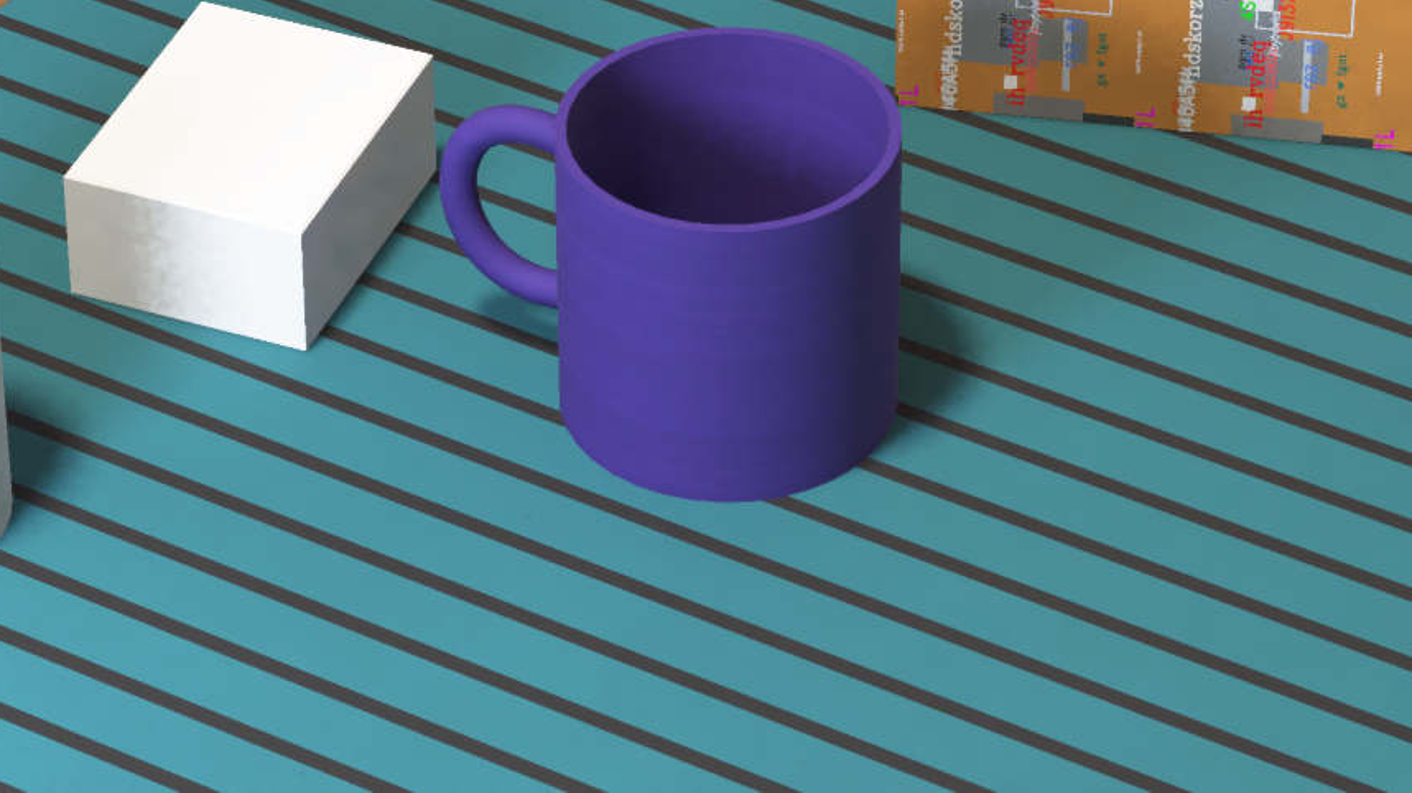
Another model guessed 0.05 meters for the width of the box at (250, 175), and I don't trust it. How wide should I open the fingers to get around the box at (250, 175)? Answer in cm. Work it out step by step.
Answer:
Distance ≈ 190.4 cm
Endpoints: (96, 134), (404, 211)
Size in the image = √((404 - 96)² + (211 - 134)²) = 317 px
Focal length ≈ 7150 px
Physical size = distance · size in the image / focal length = 190.4 · 317 / 7150 = 8.4 cm
